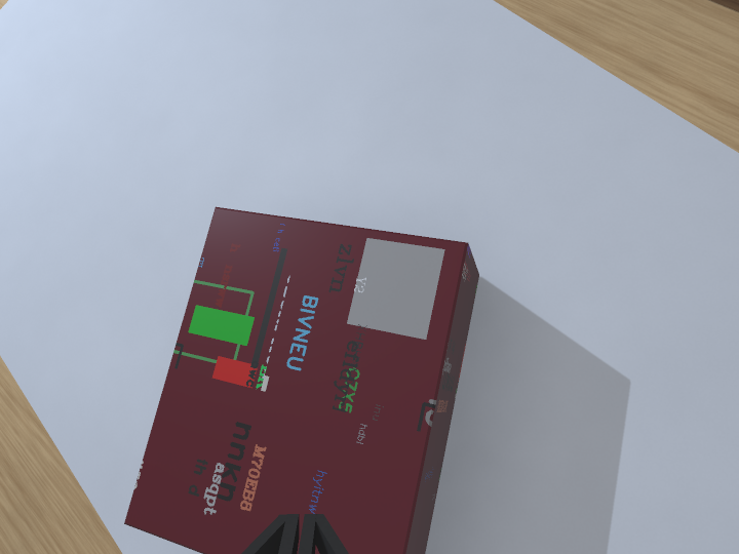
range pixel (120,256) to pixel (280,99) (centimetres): 10.9
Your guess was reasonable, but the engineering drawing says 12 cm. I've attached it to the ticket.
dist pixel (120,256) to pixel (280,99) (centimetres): 12
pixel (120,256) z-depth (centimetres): 29
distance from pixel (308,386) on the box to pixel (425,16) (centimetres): 19.4
